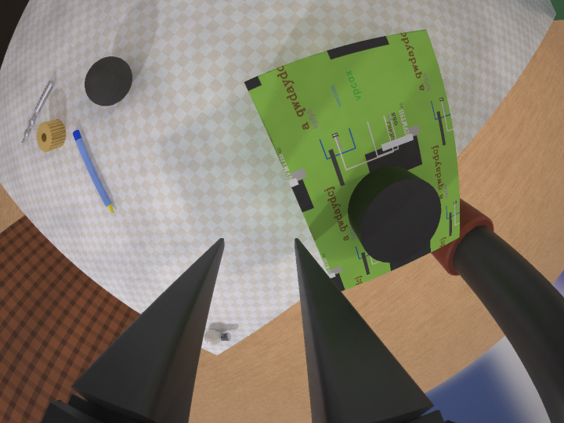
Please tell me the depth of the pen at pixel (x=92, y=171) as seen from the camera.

I'd say 0.184 metres.

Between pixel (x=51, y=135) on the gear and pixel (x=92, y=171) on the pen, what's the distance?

Straight line: 0.064 metres.

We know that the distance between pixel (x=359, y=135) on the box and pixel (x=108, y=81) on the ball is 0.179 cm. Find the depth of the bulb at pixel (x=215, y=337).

Roughly 0.276 metres from the viewpoint.

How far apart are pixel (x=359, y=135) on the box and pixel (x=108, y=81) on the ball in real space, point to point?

Roughly 0.179 metres. The 0.179 cm figure must have the wrong number or unit.

